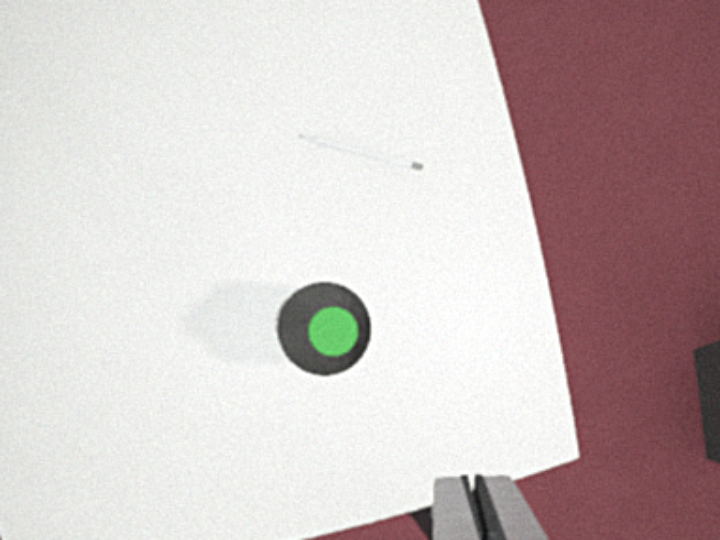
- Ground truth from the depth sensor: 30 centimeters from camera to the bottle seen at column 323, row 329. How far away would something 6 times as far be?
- 180 centimeters
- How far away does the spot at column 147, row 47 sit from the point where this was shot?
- 43.3 centimeters
